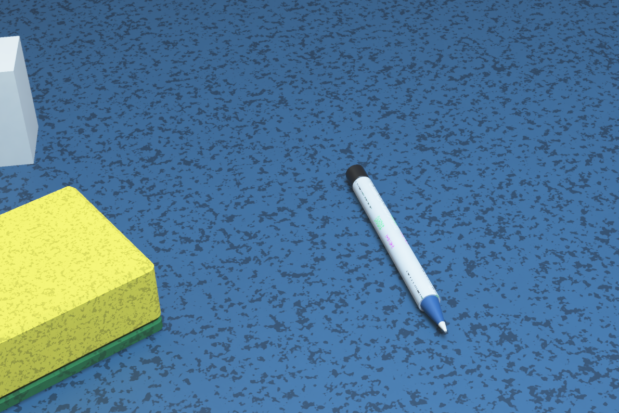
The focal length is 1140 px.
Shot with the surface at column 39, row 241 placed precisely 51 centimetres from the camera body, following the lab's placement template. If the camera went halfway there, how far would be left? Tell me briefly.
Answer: Going by the figure you gave, it's 25.5 centimetres.
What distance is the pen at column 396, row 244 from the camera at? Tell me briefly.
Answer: The pen at column 396, row 244 sits 54.5 centimetres from the camera.
